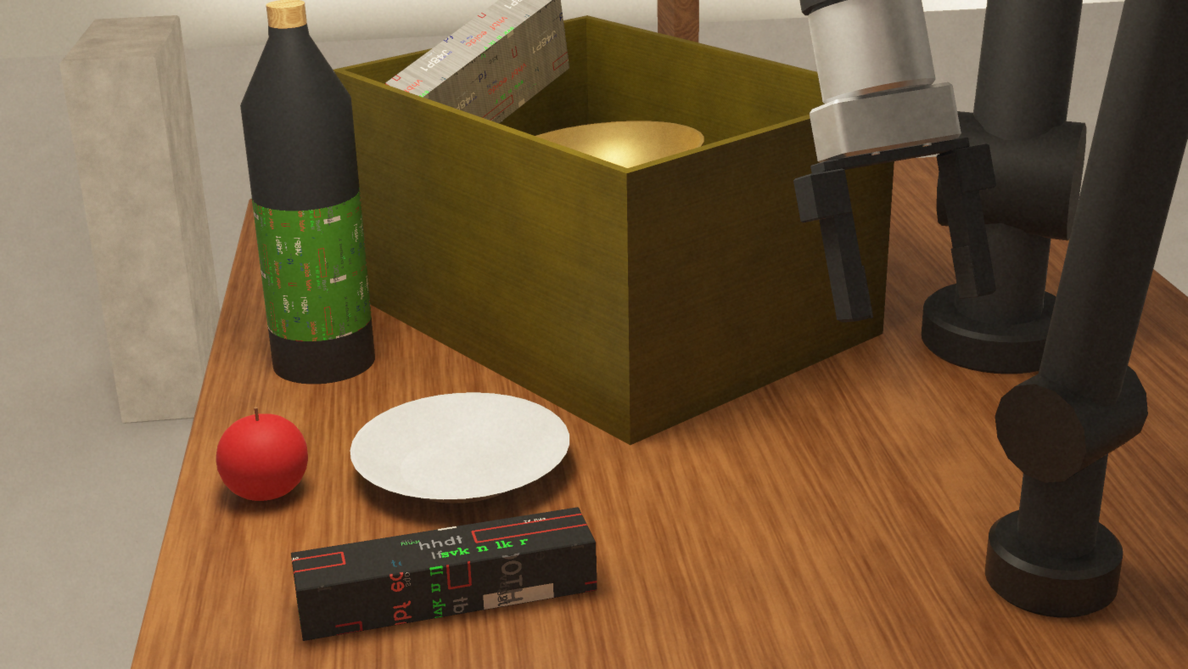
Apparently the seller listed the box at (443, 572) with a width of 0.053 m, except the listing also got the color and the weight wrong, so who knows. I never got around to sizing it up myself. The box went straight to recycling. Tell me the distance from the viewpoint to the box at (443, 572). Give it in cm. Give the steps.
Actual size ≈ 5.7 cm
Endpoints: (439, 528), (452, 615)
Size in the image = sqrt((452 - 439)^2 + (615 - 528)^2) = 88 px
Focal length ≈ 1490 px
Depth = focal length * actual size / size in the image = 1490 * 5.7 / 88 = 96.5 cm
